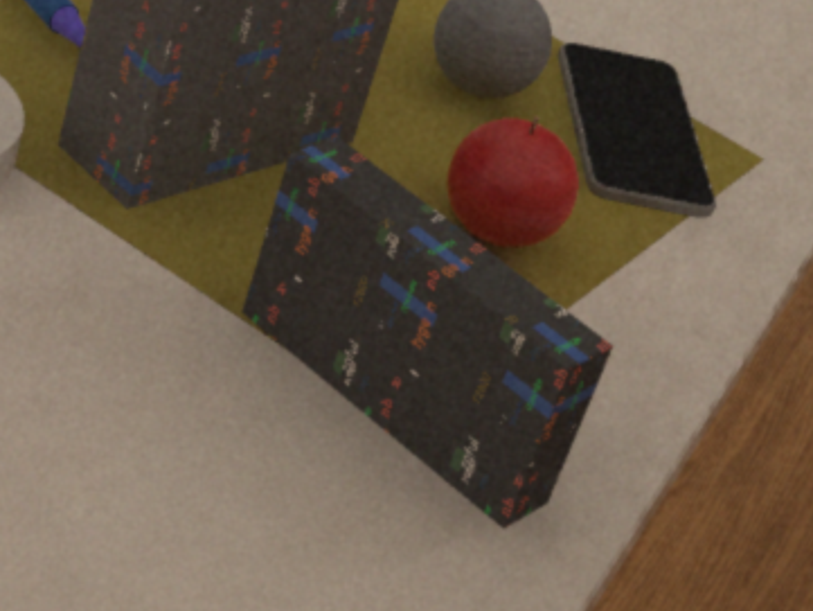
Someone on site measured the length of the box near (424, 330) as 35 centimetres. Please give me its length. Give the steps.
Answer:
Physical size: about 35.0 cm (given)
No estimate is needed, so the answer is 35.0 cm.
